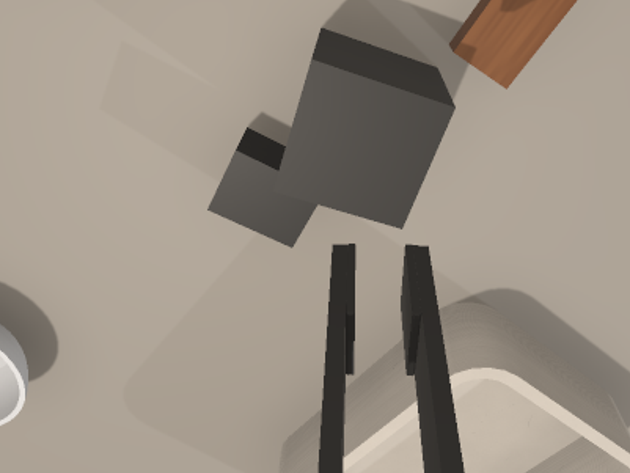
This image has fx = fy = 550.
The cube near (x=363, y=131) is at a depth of 198 mm.
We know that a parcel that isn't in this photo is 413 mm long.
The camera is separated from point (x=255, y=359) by 334 mm.
